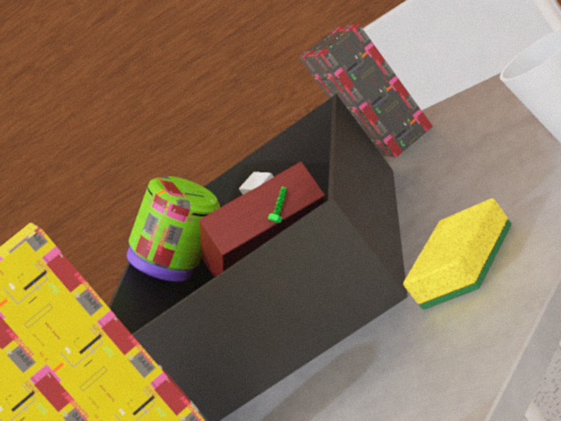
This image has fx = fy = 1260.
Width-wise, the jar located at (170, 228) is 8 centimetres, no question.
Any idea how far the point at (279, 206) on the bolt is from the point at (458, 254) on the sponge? 35 centimetres
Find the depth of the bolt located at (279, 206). 145 centimetres
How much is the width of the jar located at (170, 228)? 8 centimetres
